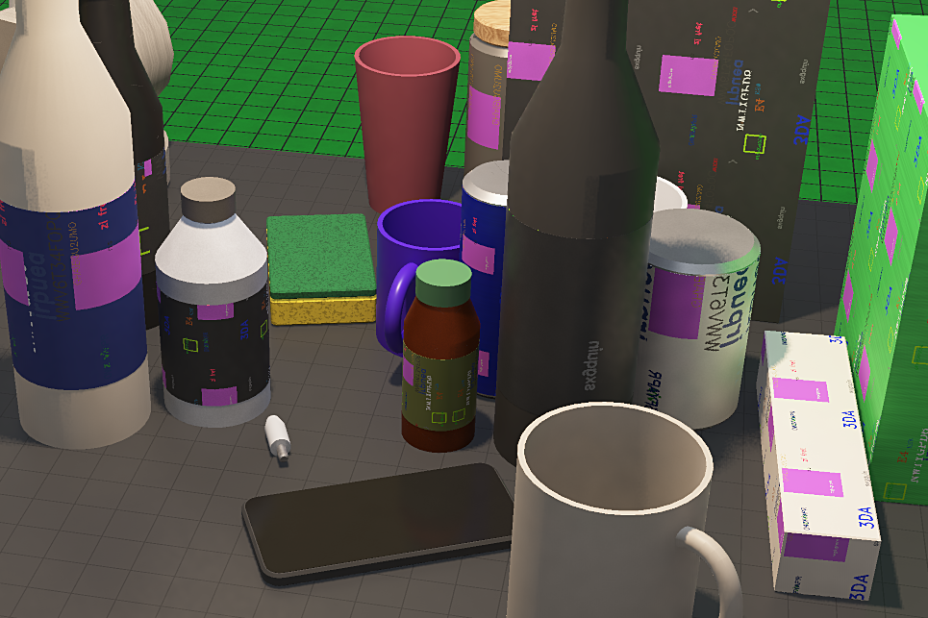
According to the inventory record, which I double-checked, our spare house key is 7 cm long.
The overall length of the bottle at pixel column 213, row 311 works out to 14 cm.
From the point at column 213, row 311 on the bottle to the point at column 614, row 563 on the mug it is 29 cm.
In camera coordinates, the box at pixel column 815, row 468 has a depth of 87 cm.
